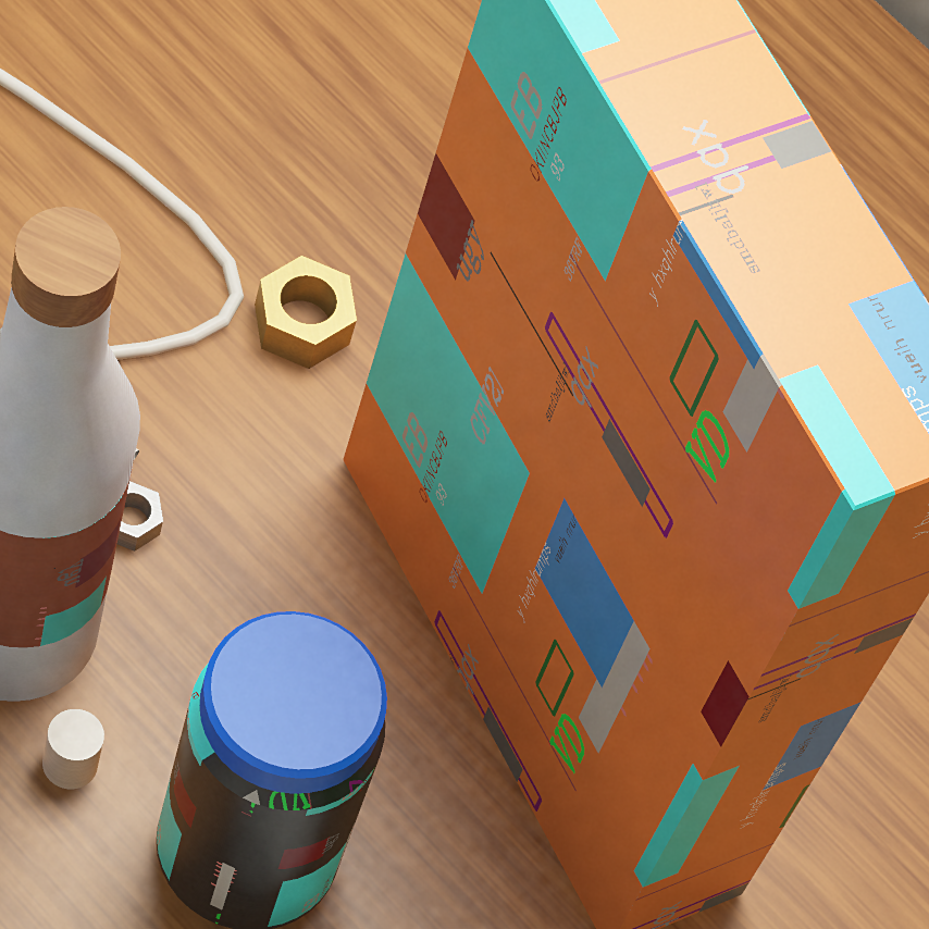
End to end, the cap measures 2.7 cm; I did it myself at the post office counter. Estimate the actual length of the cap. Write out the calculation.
Actual span = 2.7 cm (given)
No estimate is needed, so the answer is 2.7 cm.
